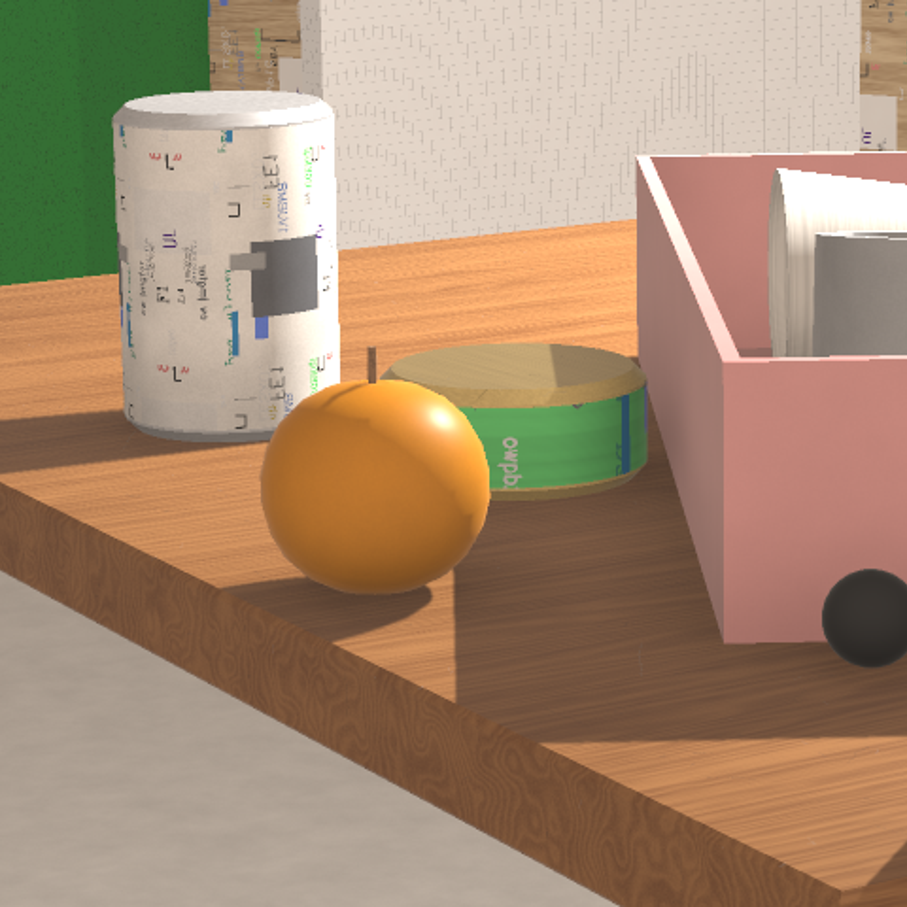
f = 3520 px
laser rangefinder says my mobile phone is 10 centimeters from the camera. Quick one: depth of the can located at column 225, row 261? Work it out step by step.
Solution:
Real size ≈ 12.0 cm
Opposite edges: (222, 91), (231, 440)
Size in pixels = √((231 - 222)² + (440 - 91)²) = 349 px
Depth = focal length × real size / size in pixels = 3520 × 12.0 / 349 = 121.0 cm
